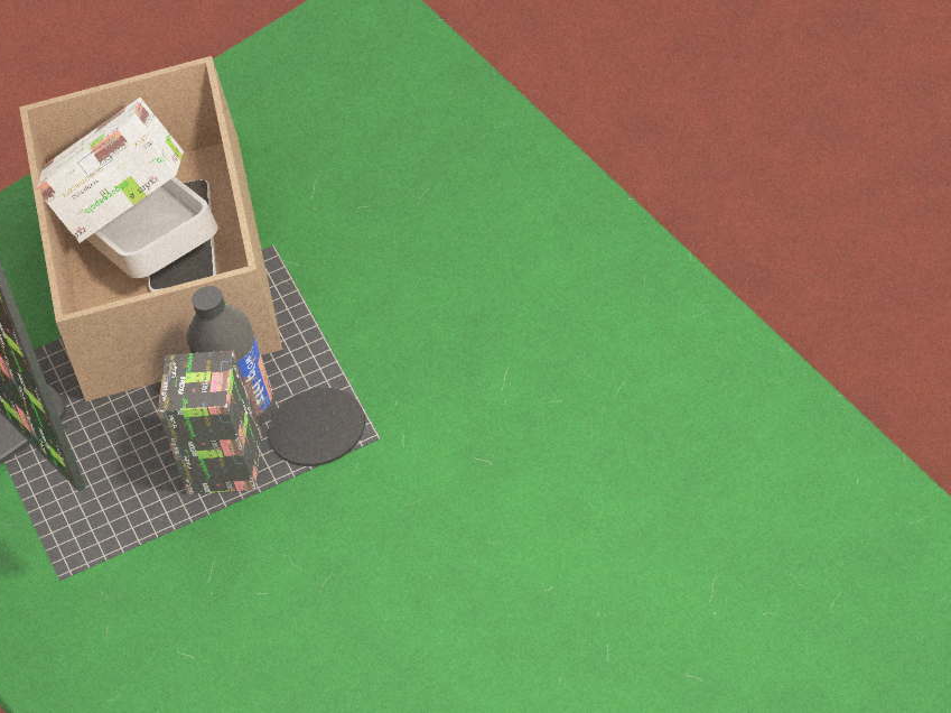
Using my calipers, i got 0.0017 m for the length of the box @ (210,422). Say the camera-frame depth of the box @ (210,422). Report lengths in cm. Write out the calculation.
0.0017 m can't be right, so I'll go by the picture.
Actual span ≈ 14.4 cm
Edges: (186, 353), (232, 491)
Apparent span = √((232 − 186)² + (491 − 353)²) = 145 px
Focal length ≈ 5120 px
Depth = focal length × actual span ÷ apparent span = 5120 × 14.4 ÷ 145 = 508.5 cm
